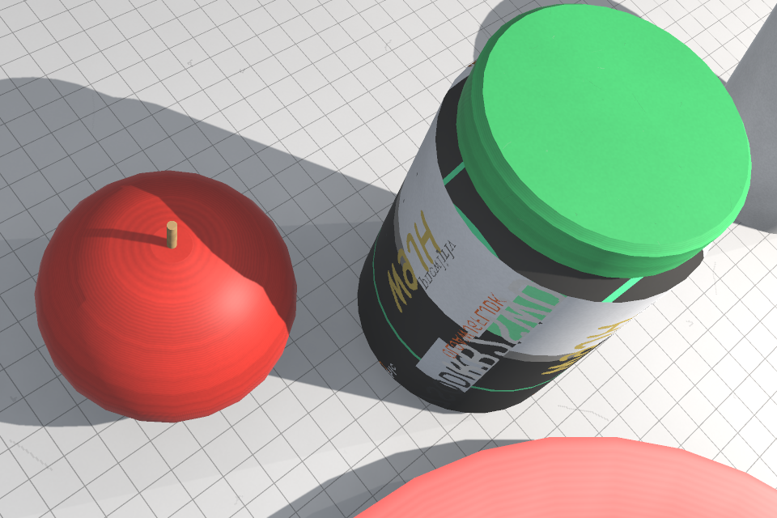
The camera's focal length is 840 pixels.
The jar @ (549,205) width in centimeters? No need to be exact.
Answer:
7
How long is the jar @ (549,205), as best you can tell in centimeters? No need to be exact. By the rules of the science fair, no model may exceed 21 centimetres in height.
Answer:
13
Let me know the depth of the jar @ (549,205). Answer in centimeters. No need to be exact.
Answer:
18
